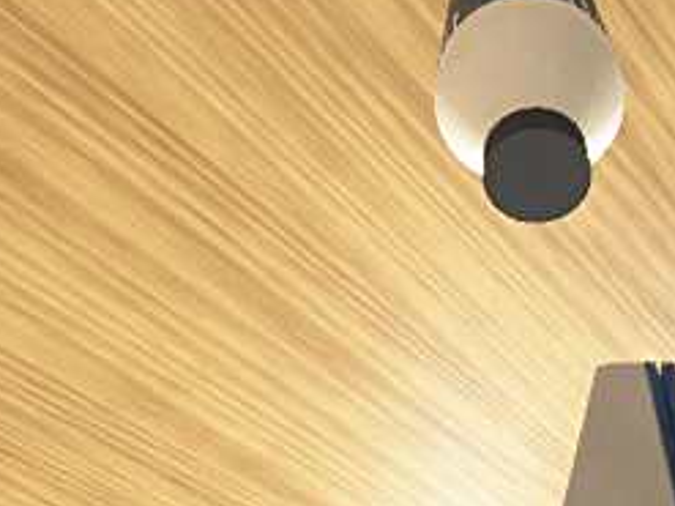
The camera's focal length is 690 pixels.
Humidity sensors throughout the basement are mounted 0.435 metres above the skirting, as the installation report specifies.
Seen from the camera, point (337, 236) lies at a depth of 0.397 metres.
